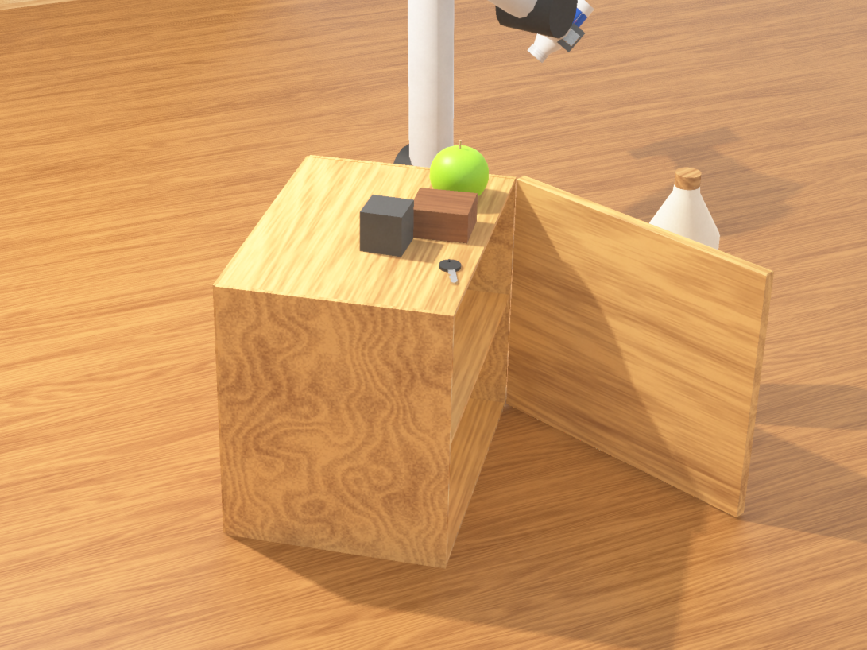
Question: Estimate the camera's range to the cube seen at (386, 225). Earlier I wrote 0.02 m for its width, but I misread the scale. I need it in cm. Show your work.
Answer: Actual span ≈ 5.6 cm
Opposite edges: (360, 224), (413, 226)
Span in the image = √((413 - 360)² + (226 - 224)²) = 53 px
Focal length ≈ 1770 px
Distance from the camera = focal length × actual span / span in the image = 1770 × 5.6 / 53 = 187.0 cm
